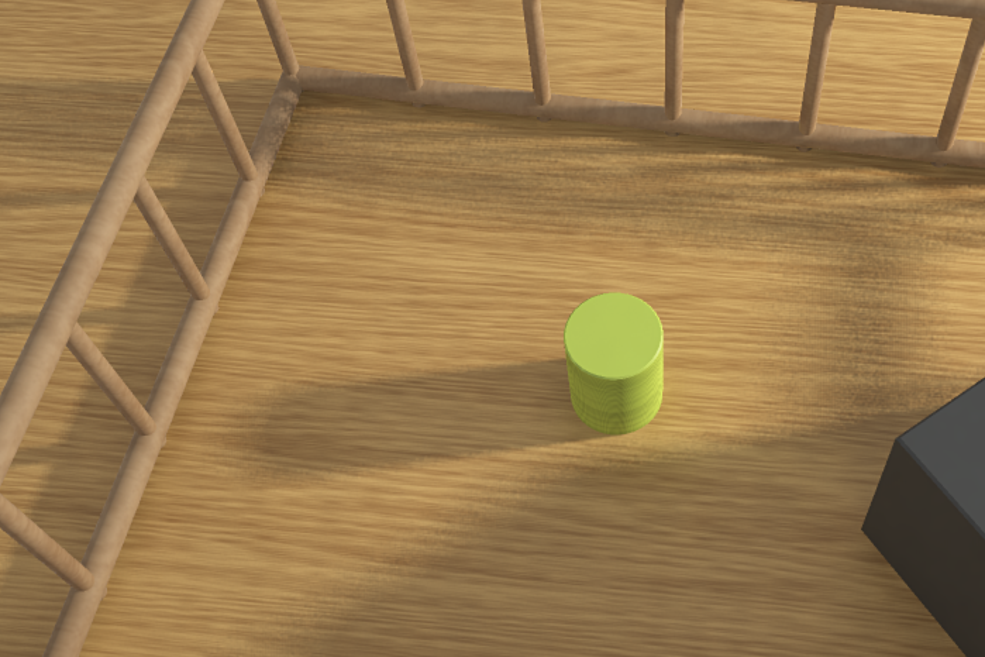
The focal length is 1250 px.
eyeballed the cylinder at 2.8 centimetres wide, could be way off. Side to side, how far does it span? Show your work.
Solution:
Depth ≈ 36.5 cm
Opposite edges: (567, 363), (661, 363)
Size in the image = 661 - 567 = 94 px
Physical size = depth * size in the image / focal length = 36.5 * 94 / 1250 = 2.7 cm
